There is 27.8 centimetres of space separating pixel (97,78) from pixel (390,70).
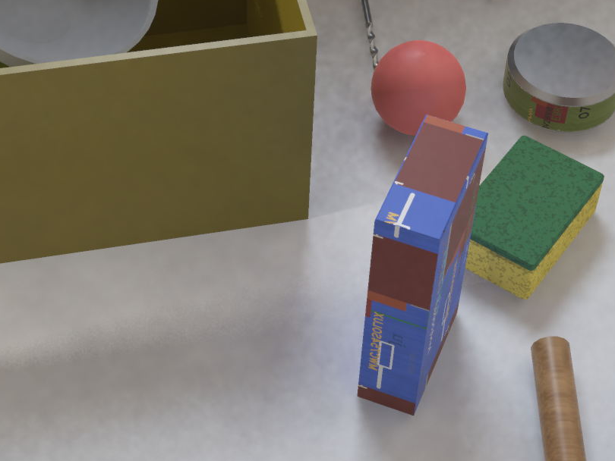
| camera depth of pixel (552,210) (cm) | 121.7 |
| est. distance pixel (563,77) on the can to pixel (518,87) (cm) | 3.8 |
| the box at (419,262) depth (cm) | 101.4 |
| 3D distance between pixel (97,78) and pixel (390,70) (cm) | 27.8 |
